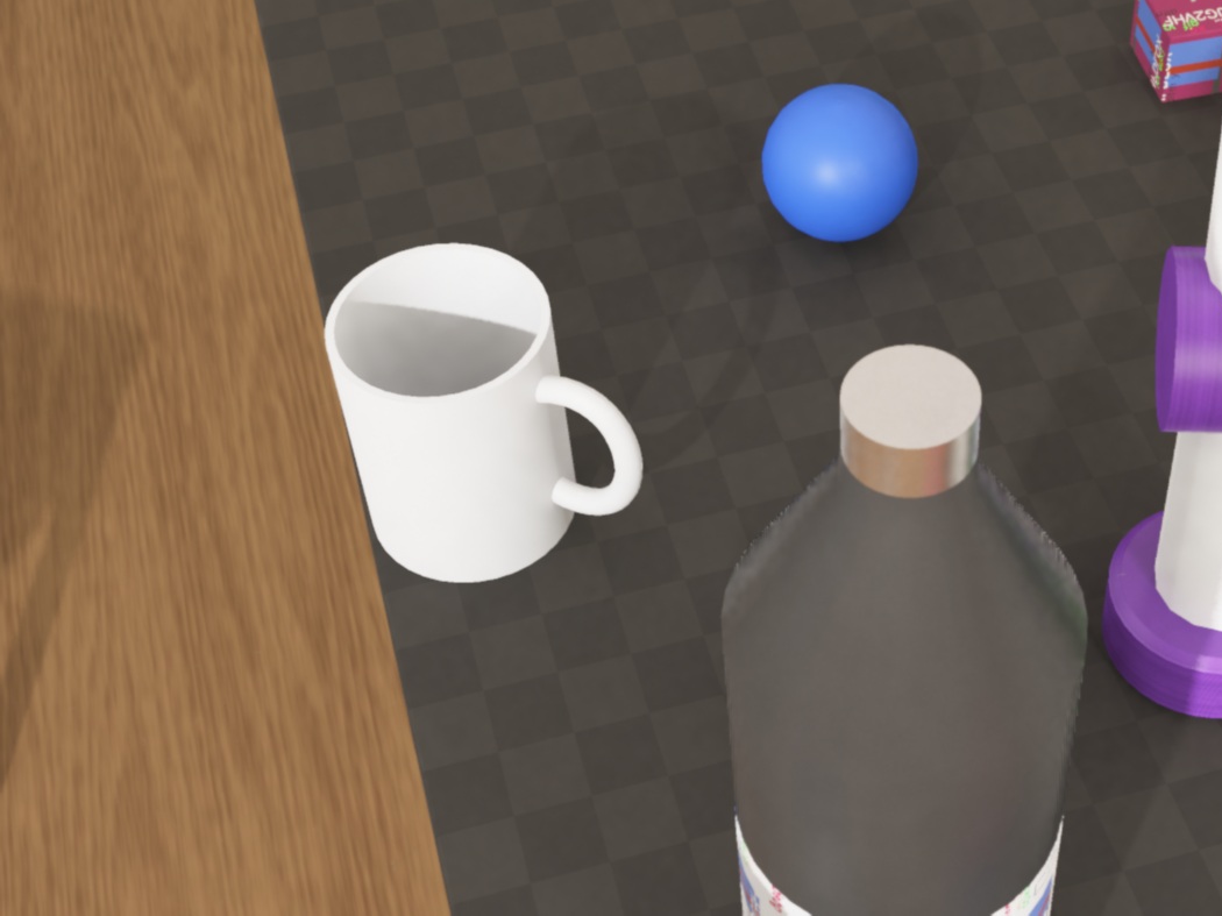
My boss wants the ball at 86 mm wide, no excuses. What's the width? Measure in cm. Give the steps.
Depth ≈ 90.8 cm
Edges: (775, 120), (904, 205)
Apparent size = sqrt((904 - 775)^2 + (205 - 120)^2) = 154 px
Focal length ≈ 2160 px
Real size = depth * apparent size / focal length = 90.8 * 154 / 2160 = 6.5 cm
